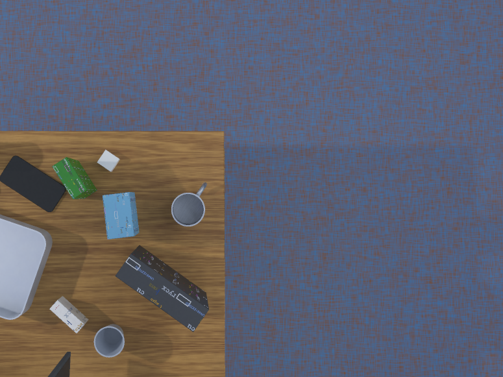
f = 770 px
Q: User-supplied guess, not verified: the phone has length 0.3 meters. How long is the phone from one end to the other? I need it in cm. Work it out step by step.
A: Distance from the camera: about 184.9 cm
Edge pixels: (6, 167), (58, 200)
Size in pixels = sqrt((58 - 6)^2 + (200 - 167)^2) = 62 px
Actual size = distance from the camera * size in pixels / focal length = 184.9 * 62 / 770 = 14.9 cm
